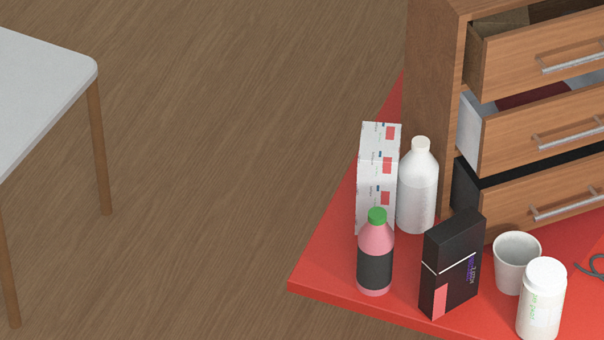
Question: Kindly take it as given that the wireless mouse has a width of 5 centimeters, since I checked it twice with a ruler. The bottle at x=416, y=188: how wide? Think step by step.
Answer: Depth ≈ 253.4 cm
Edges: (398, 183), (436, 186)
Apparent size = √((436 - 398)² + (186 - 183)²) = 38 px
Focal length ≈ 1540 px
Physical size = depth · apparent size / focal length = 253.4 · 38 / 1540 = 6.3 cm
